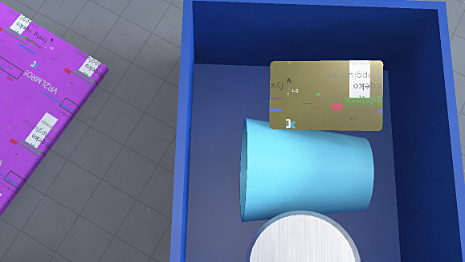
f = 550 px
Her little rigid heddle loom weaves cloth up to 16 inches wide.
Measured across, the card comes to 2.1 inches.
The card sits 16.8 inches from the camera.
